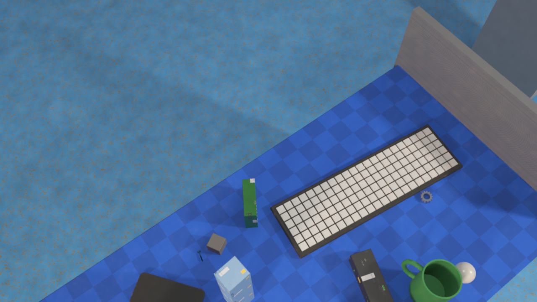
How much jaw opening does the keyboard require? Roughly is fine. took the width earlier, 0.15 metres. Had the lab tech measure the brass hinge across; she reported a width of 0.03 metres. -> 0.15 metres
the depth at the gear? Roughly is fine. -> 1.31 metres
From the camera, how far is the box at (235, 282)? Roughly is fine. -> 0.99 metres
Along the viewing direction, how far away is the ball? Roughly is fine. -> 1.17 metres
